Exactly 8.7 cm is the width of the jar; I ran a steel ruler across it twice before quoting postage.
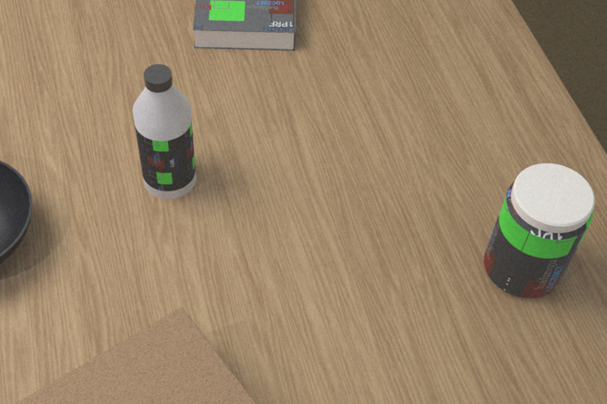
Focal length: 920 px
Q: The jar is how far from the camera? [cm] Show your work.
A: Actual size ≈ 8.7 cm (your figure)
Edges: (499, 211), (576, 249)
Size in the image = √((576 − 499)² + (249 − 211)²) = 86 px
Depth = focal length × actual size ÷ size in the image = 920 × 8.7 ÷ 86 = 93.1 cm
